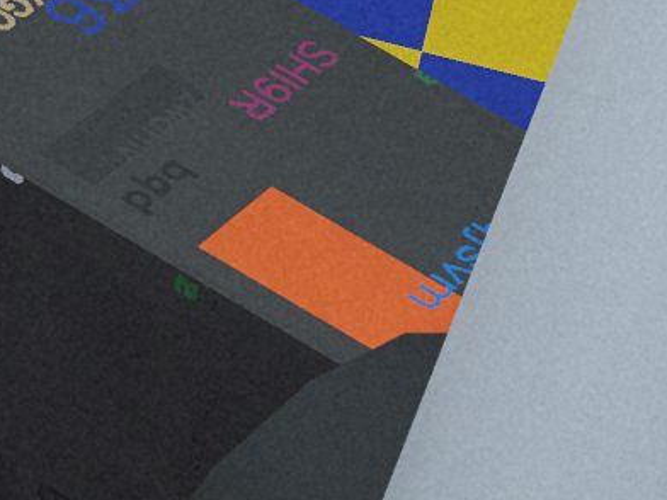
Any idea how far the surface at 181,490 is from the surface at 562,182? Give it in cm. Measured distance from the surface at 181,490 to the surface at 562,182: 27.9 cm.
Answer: 27.9 cm
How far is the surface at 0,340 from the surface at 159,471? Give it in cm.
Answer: 3.2 cm
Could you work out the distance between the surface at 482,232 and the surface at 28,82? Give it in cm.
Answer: 7.2 cm
